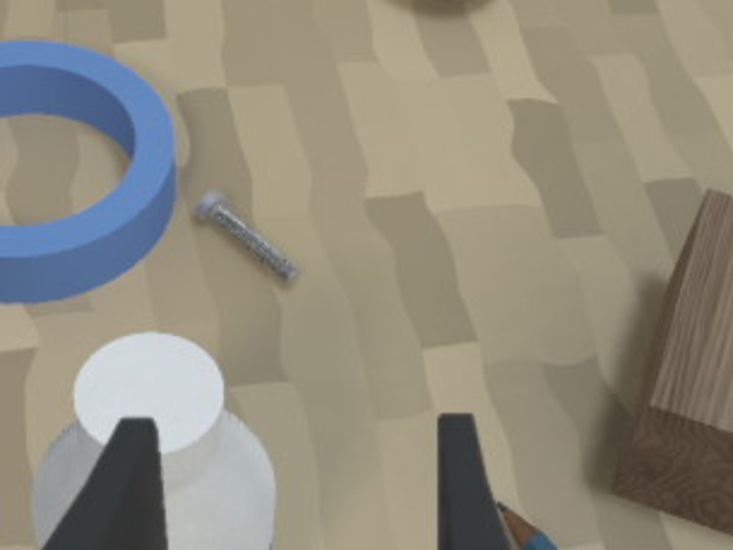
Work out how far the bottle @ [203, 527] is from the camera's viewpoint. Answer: approximately 0.288 m
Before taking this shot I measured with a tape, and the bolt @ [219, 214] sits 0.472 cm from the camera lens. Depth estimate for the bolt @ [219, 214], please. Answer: Roughly 0.472 m. The 0.472 cm figure must have the wrong number or unit.
